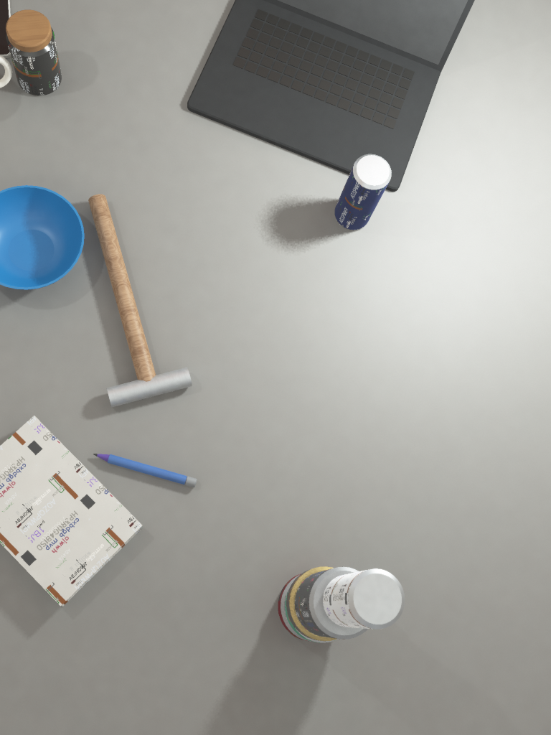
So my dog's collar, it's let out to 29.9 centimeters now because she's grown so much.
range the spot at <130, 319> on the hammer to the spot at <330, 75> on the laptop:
50.3 centimeters
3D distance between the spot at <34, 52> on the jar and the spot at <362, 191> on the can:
48.5 centimeters
